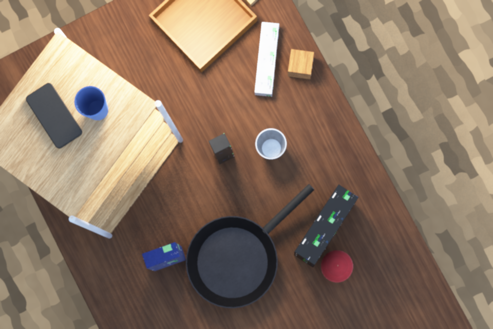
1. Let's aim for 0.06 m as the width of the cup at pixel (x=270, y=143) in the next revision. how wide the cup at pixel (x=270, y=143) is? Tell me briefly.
Edge to edge, the cup at pixel (x=270, y=143) spans 0.08 m.
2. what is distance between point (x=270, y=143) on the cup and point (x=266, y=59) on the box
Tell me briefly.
Going straight from point (x=270, y=143) on the cup to point (x=266, y=59) on the box covers 0.23 m.
